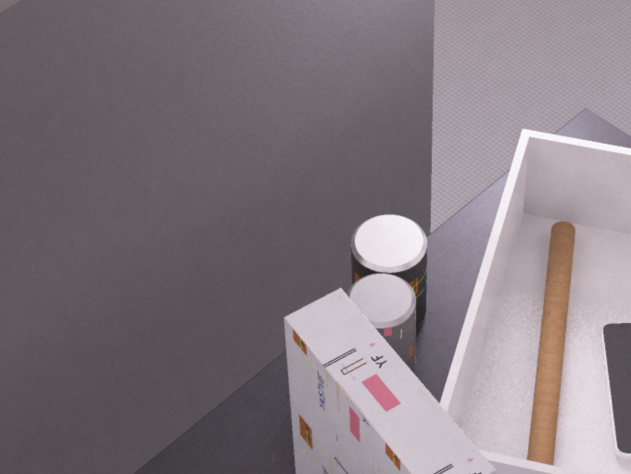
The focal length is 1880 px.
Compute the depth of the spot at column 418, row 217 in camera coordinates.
around 2.46 m
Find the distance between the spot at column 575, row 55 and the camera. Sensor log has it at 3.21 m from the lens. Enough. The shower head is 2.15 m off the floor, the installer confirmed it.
3.21 m
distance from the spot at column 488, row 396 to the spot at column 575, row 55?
around 1.49 m
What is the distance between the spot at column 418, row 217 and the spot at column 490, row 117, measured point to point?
around 0.7 m
